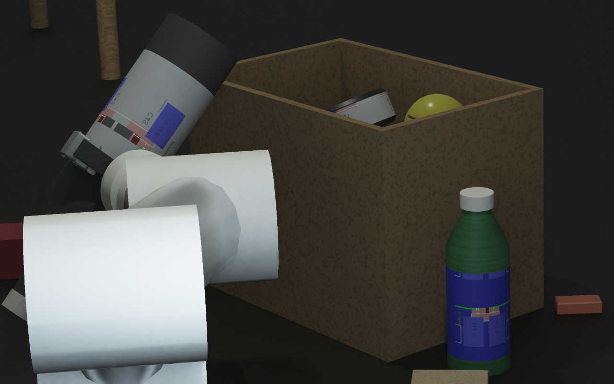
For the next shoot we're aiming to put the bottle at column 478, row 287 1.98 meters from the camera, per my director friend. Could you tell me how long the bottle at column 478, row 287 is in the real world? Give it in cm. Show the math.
Depth ~ 176.0 cm
Edges: (476, 187), (479, 369)
Span in pixels = sqrt((479 - 476)**2 + (369 - 187)**2) = 182 px
Focal length ~ 1980 px
Physical span = depth * span in pixels / focal length = 176.0 * 182 / 1980 = 16.2 cm
